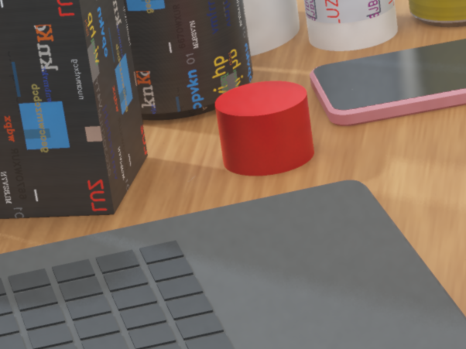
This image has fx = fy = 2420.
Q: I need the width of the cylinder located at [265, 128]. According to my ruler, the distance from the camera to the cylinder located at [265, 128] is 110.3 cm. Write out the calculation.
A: Depth ≈ 110.3 cm (your figure)
Endpoints: (219, 135), (309, 122)
Span in the image = √((309 - 219)² + (135 - 122)²) = 91 px
Real span = depth × span in the image / focal length = 110.3 × 91 / 2420 = 4.1 cm
